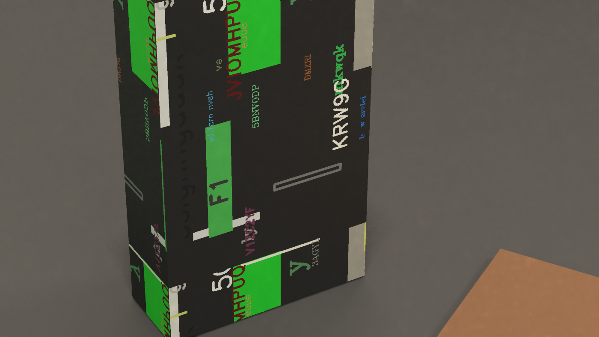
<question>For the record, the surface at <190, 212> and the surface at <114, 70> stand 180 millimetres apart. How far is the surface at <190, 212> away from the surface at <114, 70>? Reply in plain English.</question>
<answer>The Euclidean distance from the surface at <190, 212> to the surface at <114, 70> measures 180 millimetres.</answer>
